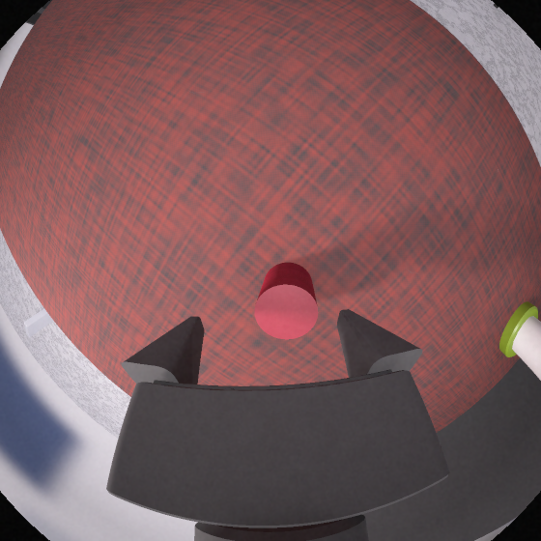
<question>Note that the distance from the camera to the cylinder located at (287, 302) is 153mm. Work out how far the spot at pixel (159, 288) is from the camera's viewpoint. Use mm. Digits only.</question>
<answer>223</answer>
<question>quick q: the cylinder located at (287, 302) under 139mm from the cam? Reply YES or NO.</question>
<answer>NO</answer>
